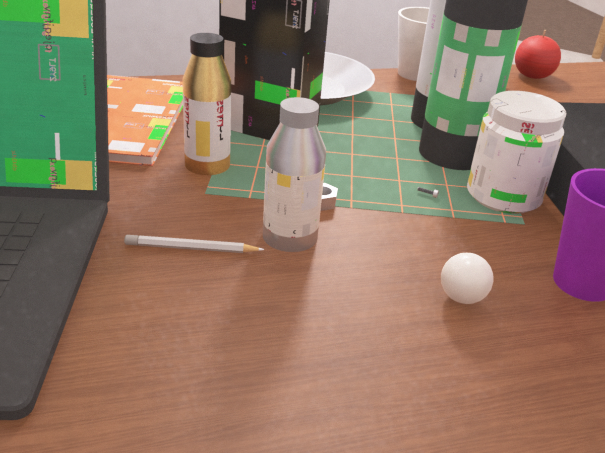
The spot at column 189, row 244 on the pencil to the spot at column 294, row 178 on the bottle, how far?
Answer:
Around 106 millimetres.
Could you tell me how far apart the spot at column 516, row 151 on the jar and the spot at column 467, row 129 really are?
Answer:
Around 91 millimetres.
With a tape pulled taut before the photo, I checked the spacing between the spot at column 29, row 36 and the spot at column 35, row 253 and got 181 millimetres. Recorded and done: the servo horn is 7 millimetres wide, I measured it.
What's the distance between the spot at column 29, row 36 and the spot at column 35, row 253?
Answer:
181 millimetres.
